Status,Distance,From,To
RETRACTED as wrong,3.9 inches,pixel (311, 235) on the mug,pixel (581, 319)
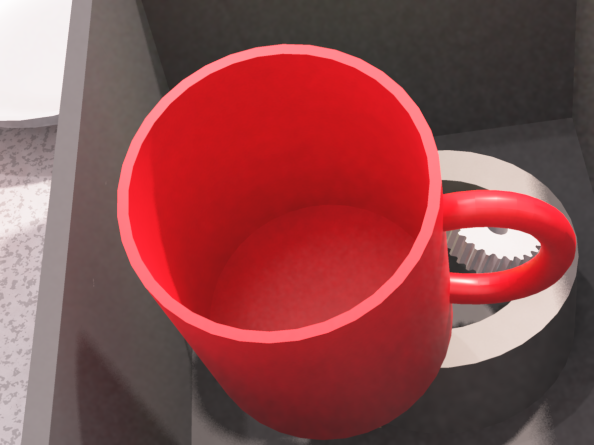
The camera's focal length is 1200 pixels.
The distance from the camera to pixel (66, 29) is 26.6 inches.
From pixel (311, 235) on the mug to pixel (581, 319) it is 5.8 inches.
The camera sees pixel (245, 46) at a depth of 21 inches.
